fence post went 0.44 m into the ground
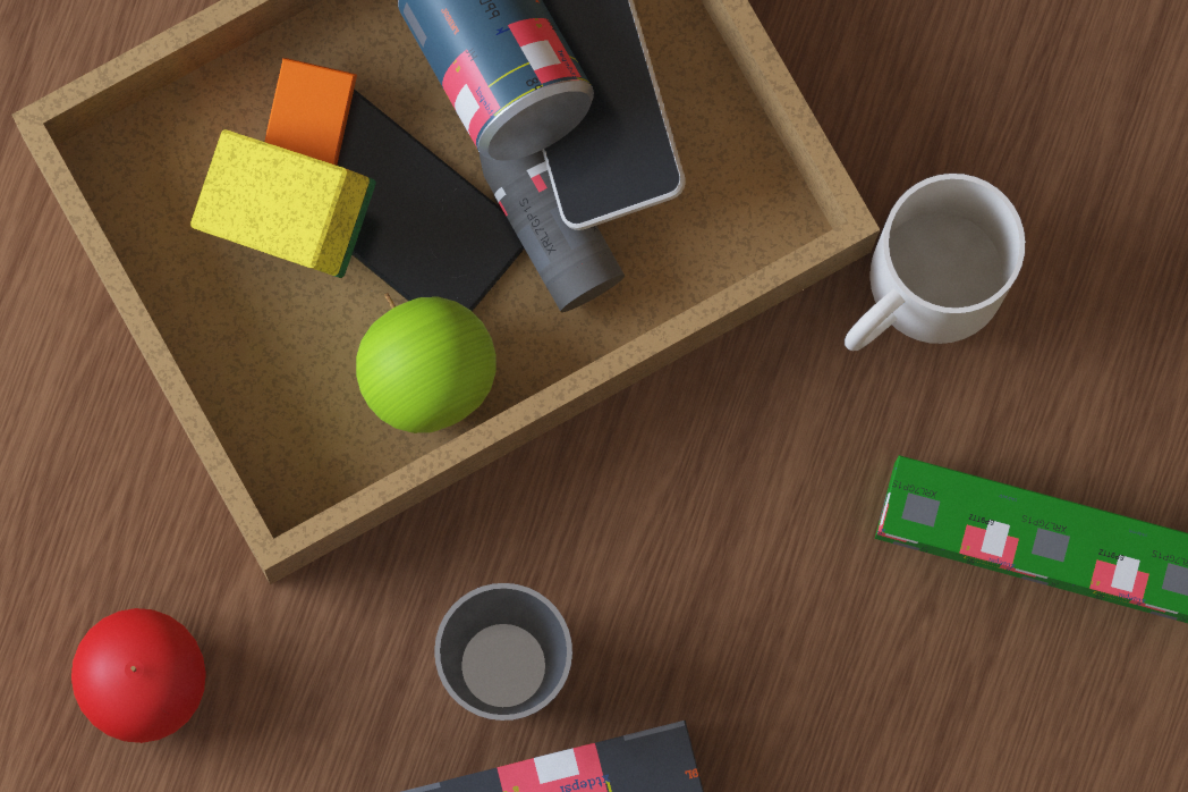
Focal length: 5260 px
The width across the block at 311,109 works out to 0.04 m.
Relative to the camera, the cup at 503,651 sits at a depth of 3.03 m.
